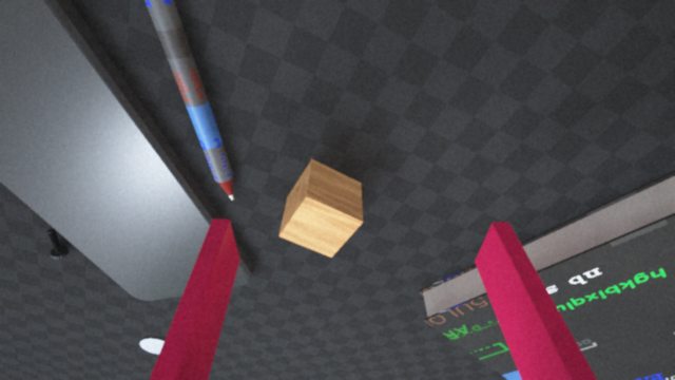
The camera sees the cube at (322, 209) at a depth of 0.119m.
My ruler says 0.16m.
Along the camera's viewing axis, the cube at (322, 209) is 0.16m out.
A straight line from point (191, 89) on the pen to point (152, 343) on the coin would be 0.269m long.
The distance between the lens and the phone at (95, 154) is 0.168m.
